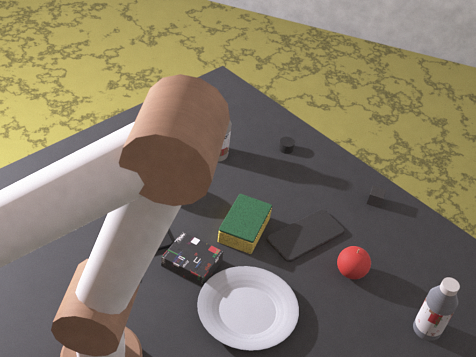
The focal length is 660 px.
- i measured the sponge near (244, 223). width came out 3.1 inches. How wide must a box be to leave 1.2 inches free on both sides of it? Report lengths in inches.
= 5.5
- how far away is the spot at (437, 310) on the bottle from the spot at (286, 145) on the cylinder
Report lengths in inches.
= 21.3
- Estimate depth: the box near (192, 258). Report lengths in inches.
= 48.2
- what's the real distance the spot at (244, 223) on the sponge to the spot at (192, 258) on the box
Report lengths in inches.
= 5.2
